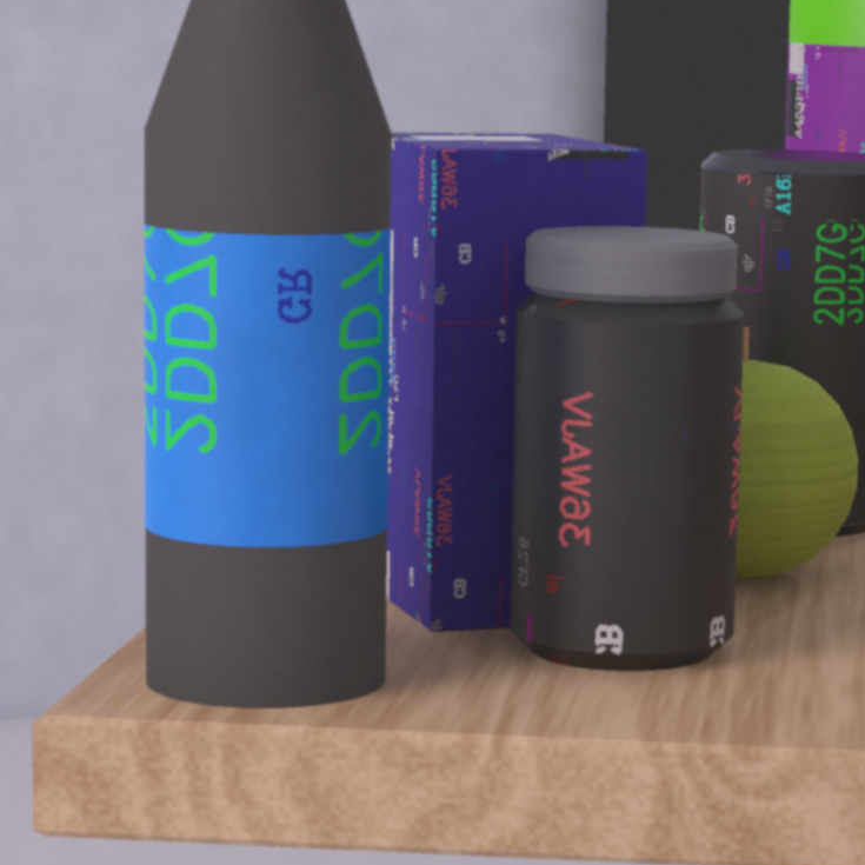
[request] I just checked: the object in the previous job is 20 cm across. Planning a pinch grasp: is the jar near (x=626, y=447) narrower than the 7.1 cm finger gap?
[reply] yes
